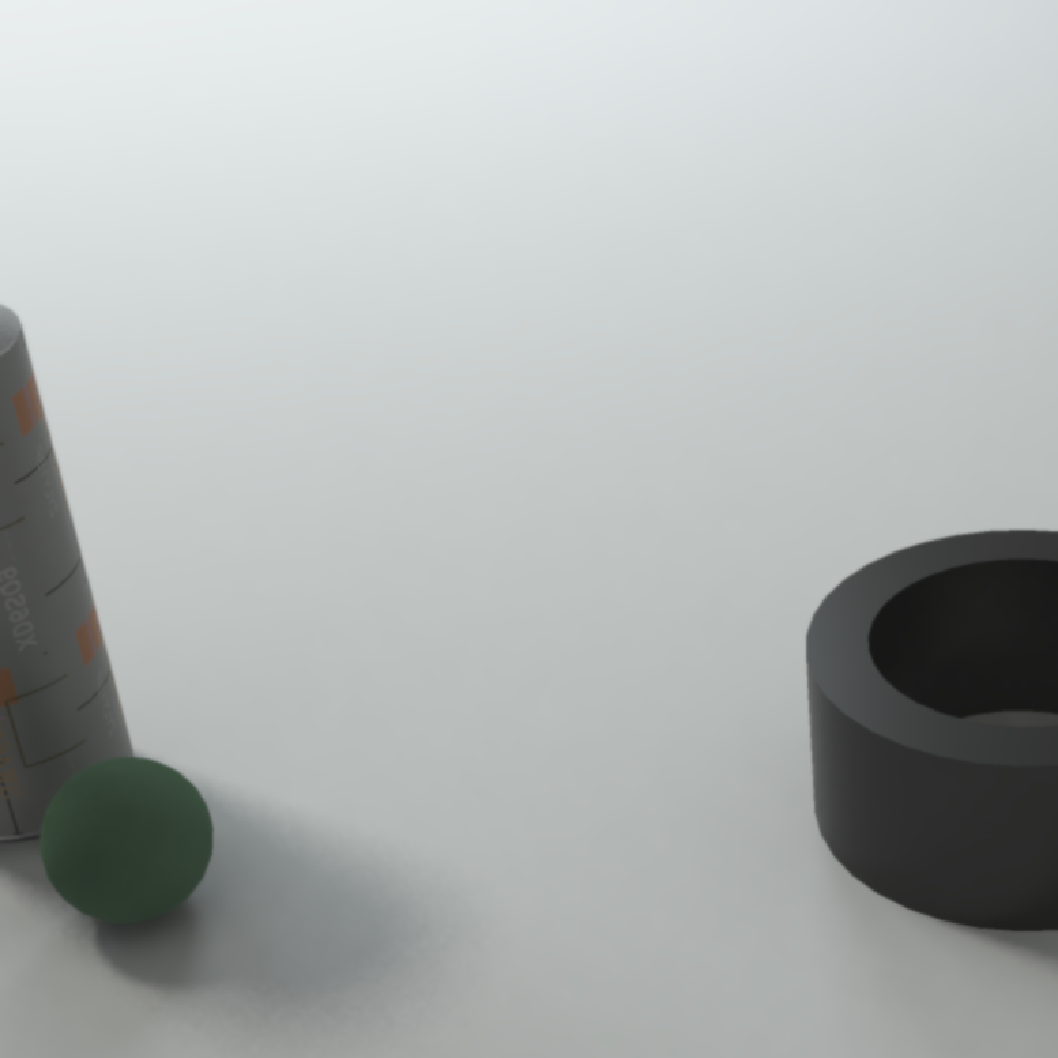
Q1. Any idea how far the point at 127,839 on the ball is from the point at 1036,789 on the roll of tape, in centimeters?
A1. 21 centimeters

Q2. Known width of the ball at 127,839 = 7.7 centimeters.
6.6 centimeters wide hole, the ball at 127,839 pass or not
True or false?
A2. False

